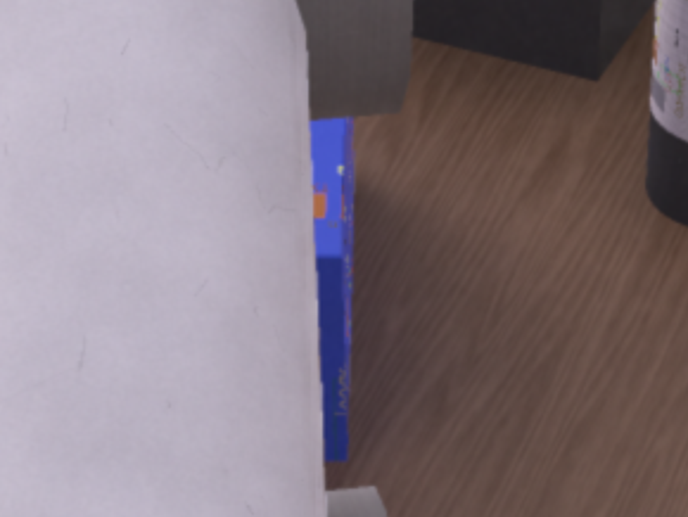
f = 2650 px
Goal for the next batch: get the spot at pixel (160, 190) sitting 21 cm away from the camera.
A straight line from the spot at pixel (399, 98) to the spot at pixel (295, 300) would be 12 cm long.
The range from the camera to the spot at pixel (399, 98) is 57 cm.
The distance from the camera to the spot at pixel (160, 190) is 46 cm.
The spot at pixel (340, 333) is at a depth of 90 cm.
